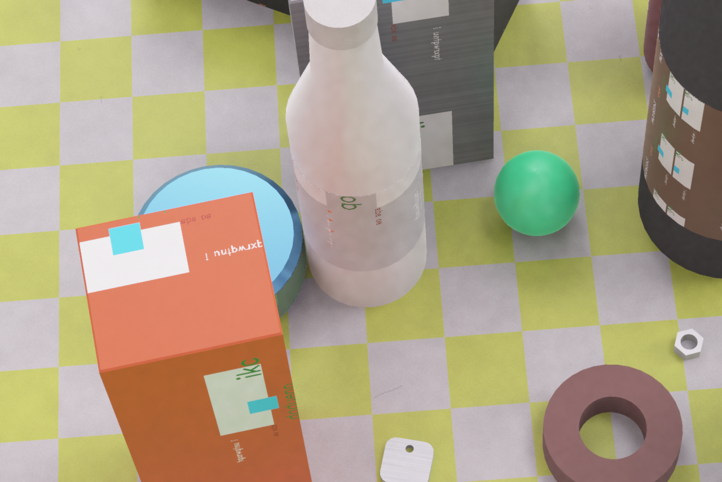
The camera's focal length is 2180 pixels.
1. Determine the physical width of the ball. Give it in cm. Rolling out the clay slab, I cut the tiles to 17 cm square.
The ball: about 4.2 cm.
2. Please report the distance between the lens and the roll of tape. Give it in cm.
104 cm from the camera.
